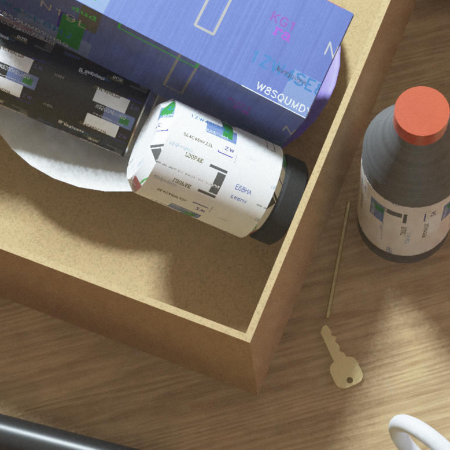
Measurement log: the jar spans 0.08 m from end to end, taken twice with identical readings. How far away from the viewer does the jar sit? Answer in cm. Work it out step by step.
Actual size ~ 8.0 cm (your figure)
Opposite edges: (137, 138), (297, 206)
Size in the image = sqrt((297 - 137)**2 + (206 - 138)**2) = 174 px
Focal length ~ 1390 px
Distance = focal length * actual size / size in the image = 1390 * 8.0 / 174 = 63.9 cm
